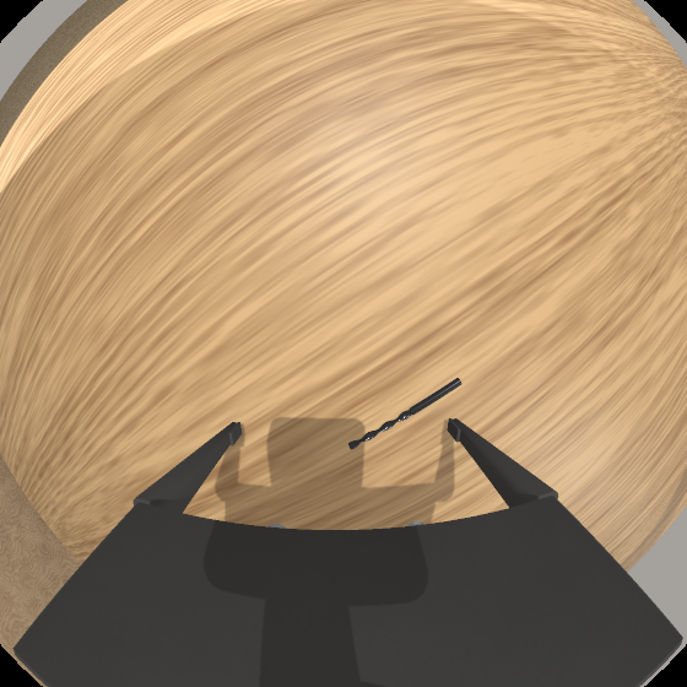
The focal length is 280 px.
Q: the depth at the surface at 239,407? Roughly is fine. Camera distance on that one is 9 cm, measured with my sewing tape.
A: 9 cm
